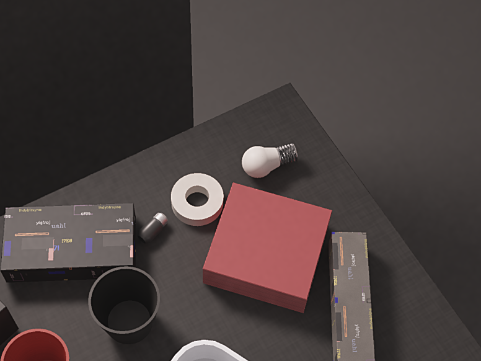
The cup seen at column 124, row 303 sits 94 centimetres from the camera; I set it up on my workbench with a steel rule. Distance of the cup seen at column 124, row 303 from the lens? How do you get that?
Distance from the camera = 94.0 cm (given)
Answer: 94.0 cm
